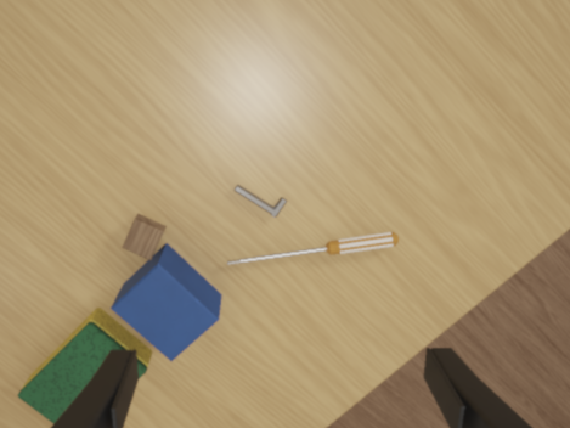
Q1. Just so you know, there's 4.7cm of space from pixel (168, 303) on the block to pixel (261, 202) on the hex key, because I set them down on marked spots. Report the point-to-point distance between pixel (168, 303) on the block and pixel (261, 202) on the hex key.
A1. 4.7cm

